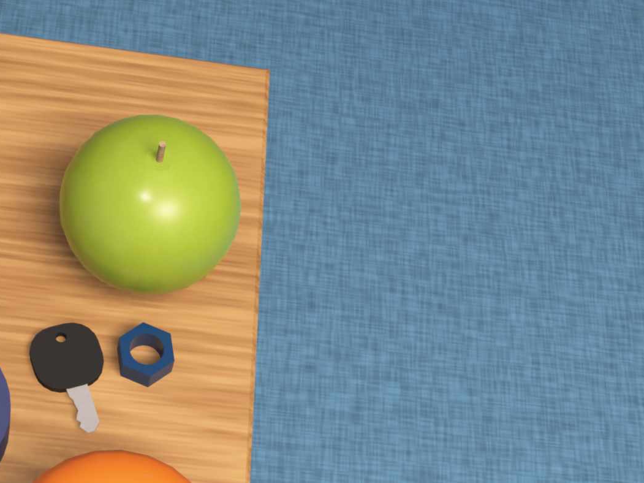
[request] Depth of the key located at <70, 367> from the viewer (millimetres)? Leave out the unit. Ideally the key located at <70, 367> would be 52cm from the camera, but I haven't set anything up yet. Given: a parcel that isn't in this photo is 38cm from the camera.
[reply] 550
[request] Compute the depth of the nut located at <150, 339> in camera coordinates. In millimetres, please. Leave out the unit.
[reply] 560
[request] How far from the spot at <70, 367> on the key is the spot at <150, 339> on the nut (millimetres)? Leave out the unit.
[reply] 32
